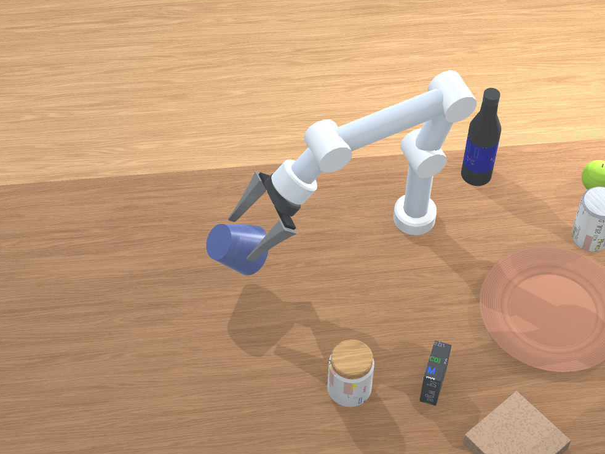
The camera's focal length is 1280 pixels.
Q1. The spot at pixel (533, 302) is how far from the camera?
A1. It's about 2.31 m away.

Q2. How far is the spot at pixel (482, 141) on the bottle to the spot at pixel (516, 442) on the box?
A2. roughly 0.57 m

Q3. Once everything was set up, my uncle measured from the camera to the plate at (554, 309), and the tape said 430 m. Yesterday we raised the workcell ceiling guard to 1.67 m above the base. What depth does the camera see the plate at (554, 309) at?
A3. 430 m can't be right. It looks like about 2.3 m.

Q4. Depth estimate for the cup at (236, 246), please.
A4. Depth: 2.21 m.

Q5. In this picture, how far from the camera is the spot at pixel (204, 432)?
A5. The depth is 2.15 m.

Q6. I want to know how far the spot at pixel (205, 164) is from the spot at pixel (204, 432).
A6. That's roughly 1.31 m.

